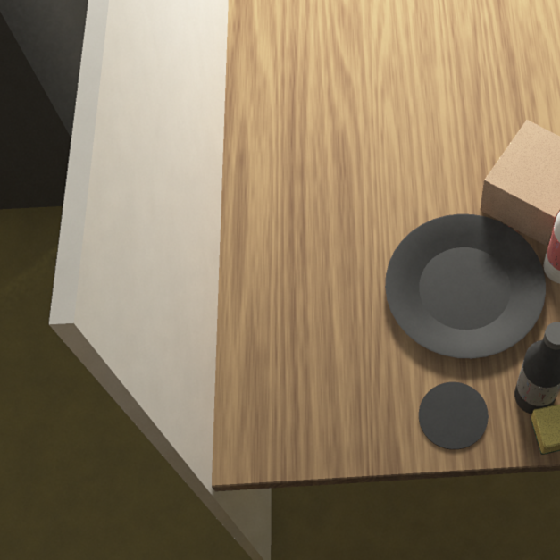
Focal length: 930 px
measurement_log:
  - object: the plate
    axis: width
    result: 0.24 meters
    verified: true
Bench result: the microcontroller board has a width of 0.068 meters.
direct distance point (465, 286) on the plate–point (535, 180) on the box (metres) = 0.19
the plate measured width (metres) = 0.24
